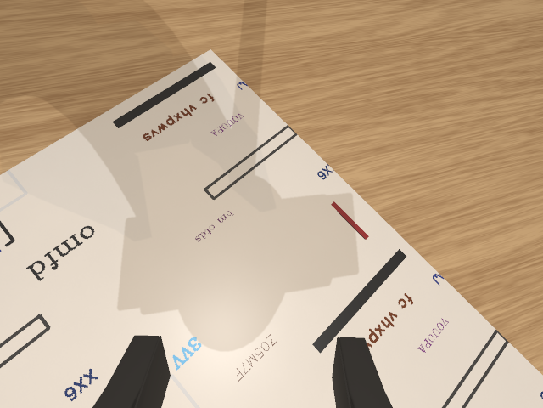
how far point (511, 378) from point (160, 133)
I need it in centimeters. 24.4 centimeters
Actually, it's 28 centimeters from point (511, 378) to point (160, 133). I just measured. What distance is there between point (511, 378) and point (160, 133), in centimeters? 28 centimeters
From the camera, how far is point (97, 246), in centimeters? 21.5 centimeters
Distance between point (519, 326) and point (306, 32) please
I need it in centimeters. 27.3 centimeters
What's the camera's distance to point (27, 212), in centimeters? 21.7 centimeters
